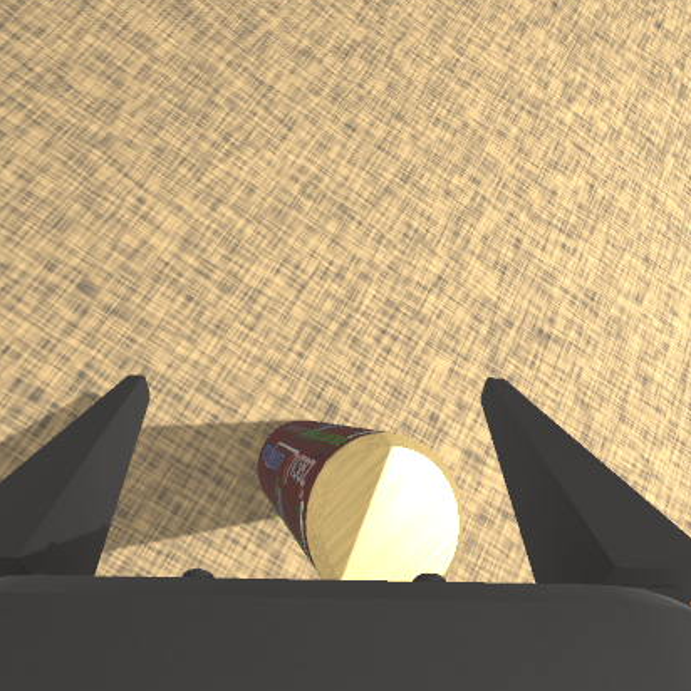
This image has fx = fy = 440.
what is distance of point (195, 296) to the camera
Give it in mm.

Roughly 259 mm

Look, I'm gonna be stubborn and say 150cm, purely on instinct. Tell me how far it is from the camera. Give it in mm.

Roughly 259 mm

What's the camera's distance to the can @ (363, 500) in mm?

Roughly 139 mm

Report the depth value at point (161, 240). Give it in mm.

Roughly 257 mm

